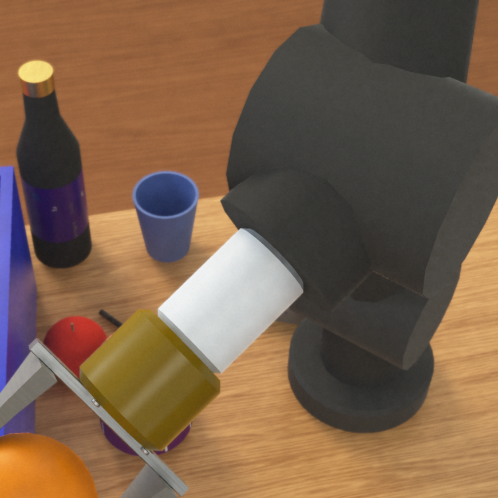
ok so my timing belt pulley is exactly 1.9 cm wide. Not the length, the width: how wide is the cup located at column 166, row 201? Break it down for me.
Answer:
Depth ≈ 105.7 cm
Edges: (139, 223), (196, 209)
Apparent size = √((196 - 139)² + (223 - 209)²) = 59 px
Focal length ≈ 1070 px
Real size = depth · apparent size / focal length = 105.7 · 59 / 1070 = 5.8 cm
